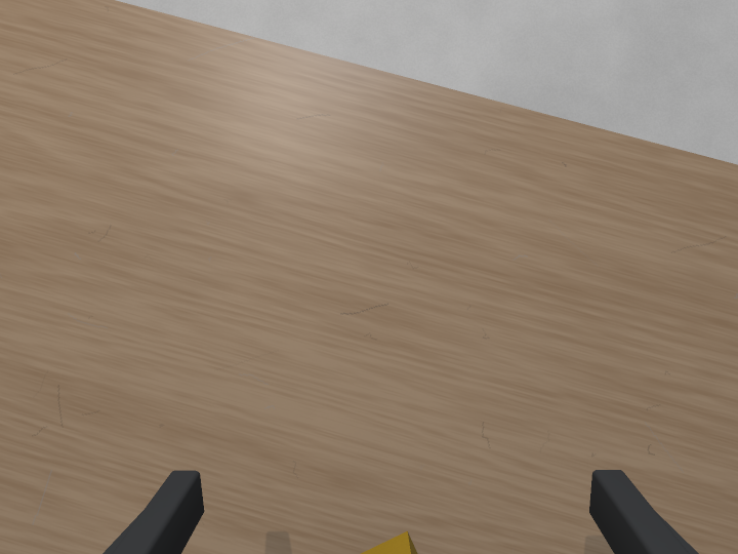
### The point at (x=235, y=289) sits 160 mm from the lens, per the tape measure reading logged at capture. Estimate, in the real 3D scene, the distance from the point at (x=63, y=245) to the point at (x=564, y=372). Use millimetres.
178

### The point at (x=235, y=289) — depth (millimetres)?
160

